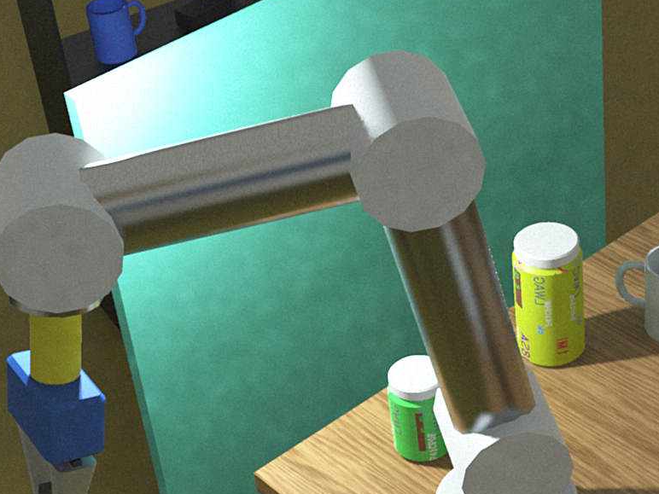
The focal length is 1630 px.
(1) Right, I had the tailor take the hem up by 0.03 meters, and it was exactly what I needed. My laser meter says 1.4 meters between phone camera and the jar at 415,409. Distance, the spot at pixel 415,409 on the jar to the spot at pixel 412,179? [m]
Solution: 0.35 meters
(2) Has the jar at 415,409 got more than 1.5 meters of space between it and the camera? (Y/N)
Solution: N
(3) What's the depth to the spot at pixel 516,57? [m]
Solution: 1.72 meters
